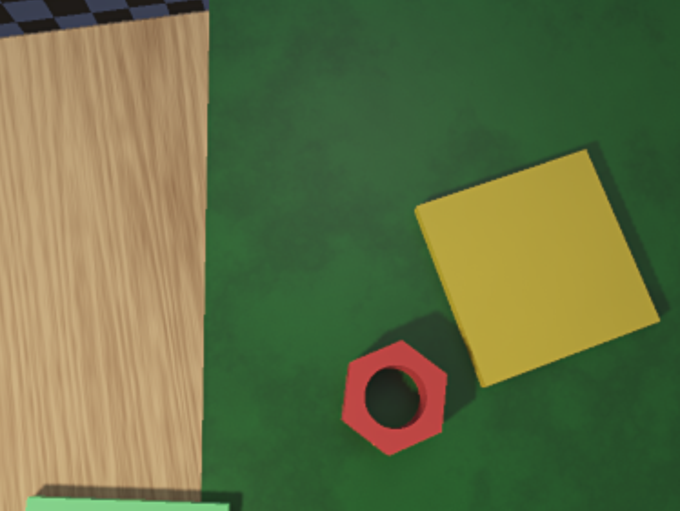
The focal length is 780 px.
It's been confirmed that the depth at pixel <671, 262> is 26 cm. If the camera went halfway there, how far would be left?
13 cm
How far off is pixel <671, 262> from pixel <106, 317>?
18.6 cm
